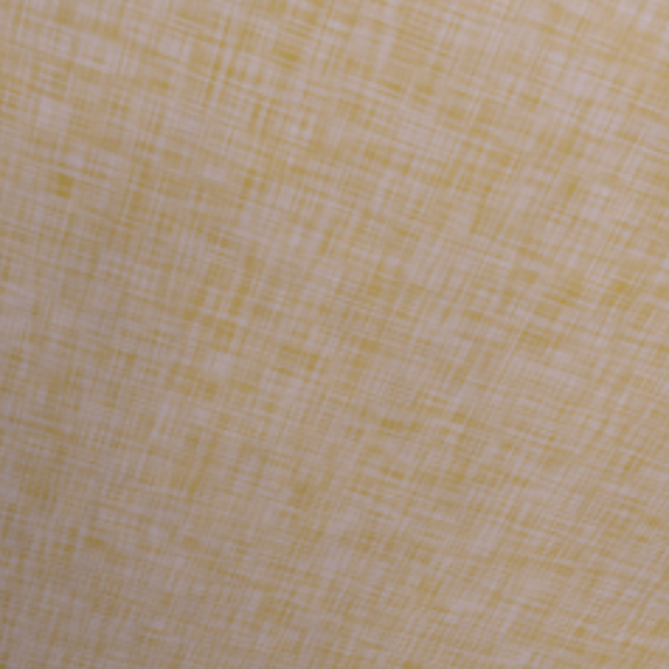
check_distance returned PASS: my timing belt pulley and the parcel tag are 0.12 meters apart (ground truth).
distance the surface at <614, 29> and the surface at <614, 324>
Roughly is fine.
approximately 0.07 meters
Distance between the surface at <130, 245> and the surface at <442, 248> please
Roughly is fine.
approximately 0.07 meters
